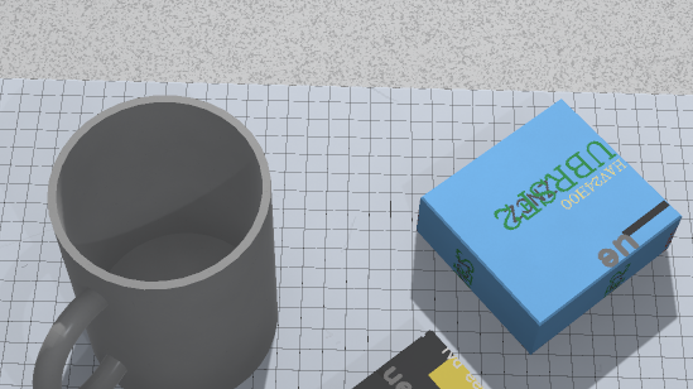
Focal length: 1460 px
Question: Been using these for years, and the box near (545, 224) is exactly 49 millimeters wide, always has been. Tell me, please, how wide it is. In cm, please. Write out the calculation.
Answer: Physical span = 4.9 cm (from the question)
Answer: 4.9 cm
